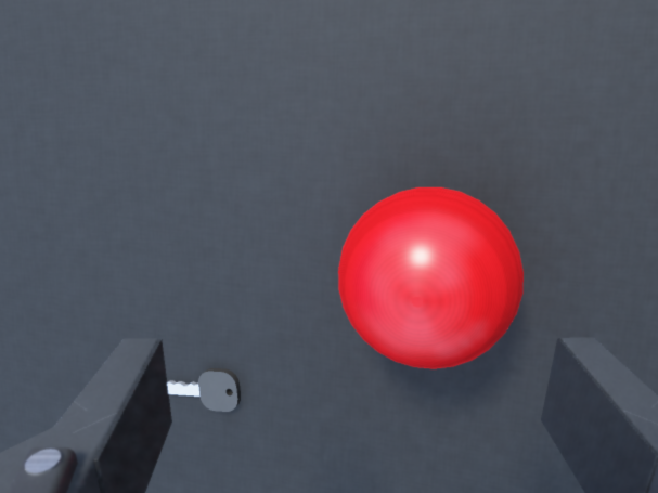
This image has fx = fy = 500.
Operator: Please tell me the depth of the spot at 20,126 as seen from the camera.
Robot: 270 mm.
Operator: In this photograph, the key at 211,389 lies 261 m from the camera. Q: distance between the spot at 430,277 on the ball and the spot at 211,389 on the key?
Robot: 154 mm.
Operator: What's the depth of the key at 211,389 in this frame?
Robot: It looks closer to 261 mm, so I'd double-check that 261 m.
